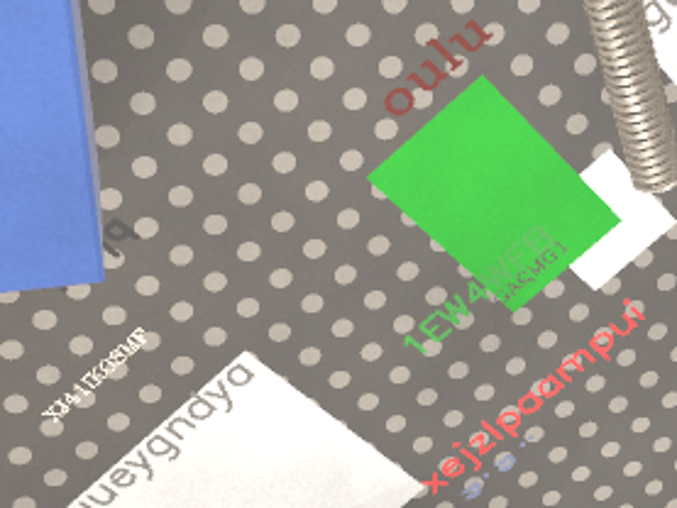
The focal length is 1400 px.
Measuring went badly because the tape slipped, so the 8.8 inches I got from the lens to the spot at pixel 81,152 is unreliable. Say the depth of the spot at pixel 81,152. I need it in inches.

7.6

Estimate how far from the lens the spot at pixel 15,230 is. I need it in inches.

7.8

